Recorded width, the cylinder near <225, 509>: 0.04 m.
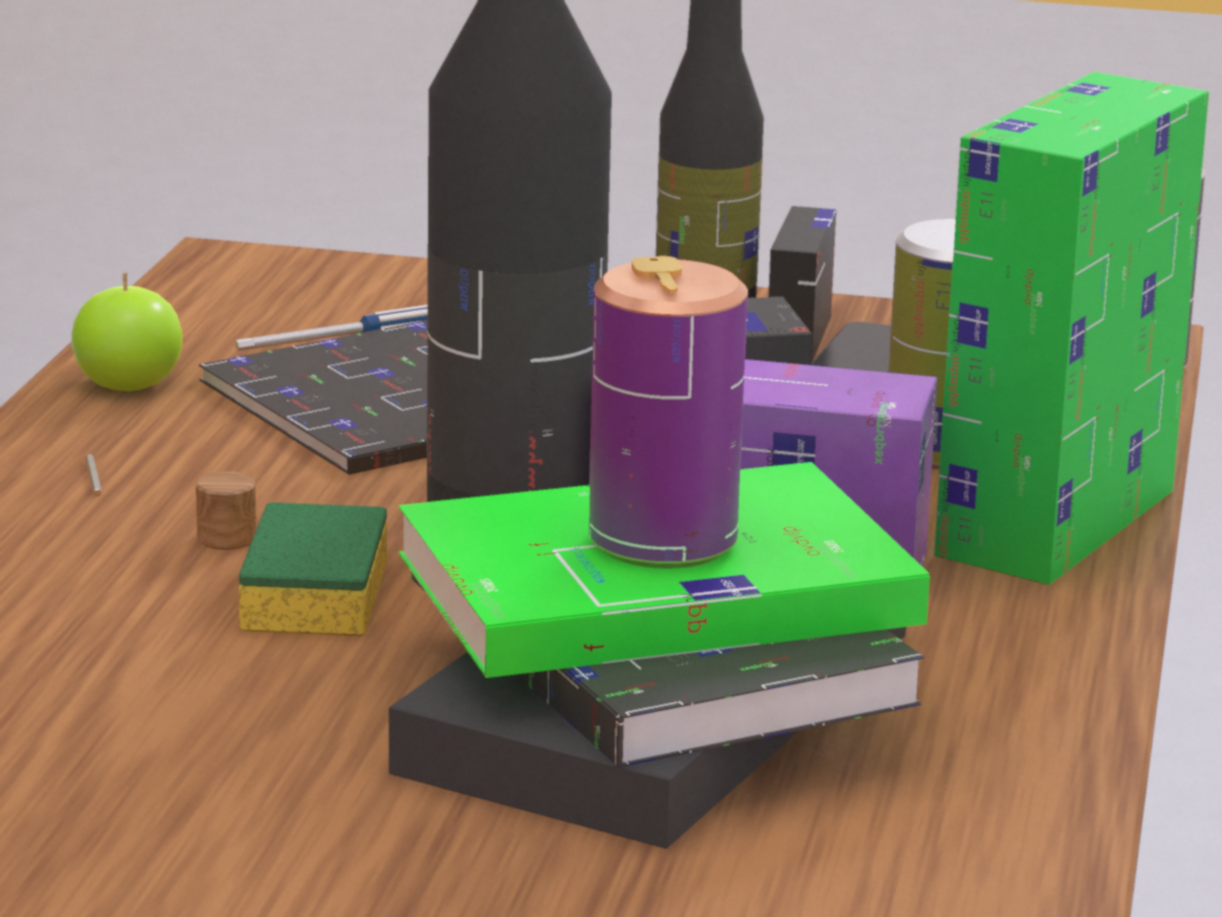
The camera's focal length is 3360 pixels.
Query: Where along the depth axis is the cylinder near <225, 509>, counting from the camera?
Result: 2.32 m
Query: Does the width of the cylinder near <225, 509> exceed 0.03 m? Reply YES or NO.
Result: YES
